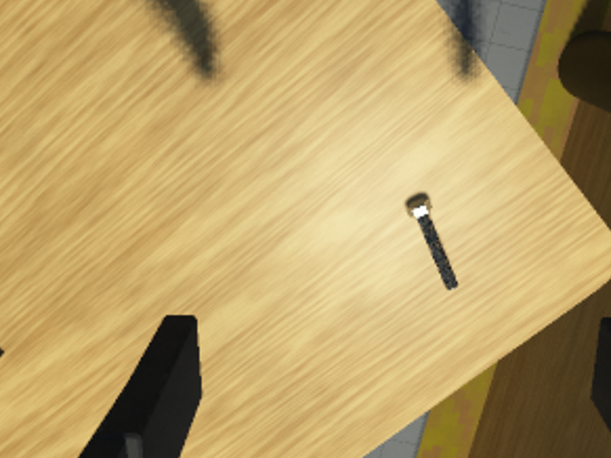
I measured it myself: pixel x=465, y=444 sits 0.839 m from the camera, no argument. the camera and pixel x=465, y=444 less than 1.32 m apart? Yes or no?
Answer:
Yes
